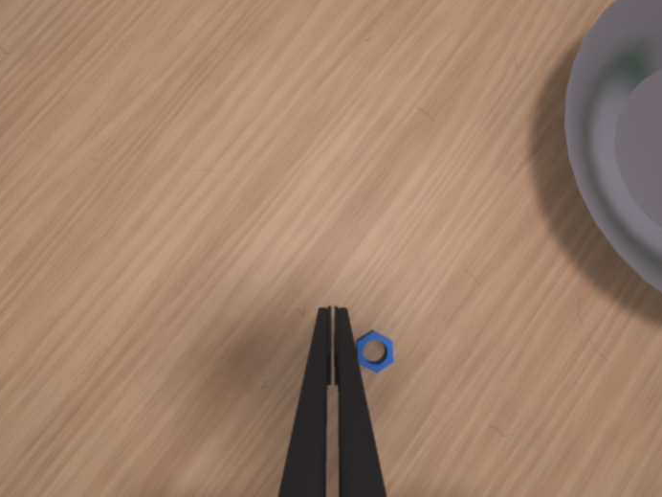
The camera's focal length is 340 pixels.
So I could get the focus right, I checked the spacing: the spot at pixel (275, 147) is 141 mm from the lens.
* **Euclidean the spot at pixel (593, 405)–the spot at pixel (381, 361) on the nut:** 83 mm.
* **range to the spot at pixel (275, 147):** 141 mm.
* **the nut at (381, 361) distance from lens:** 127 mm.
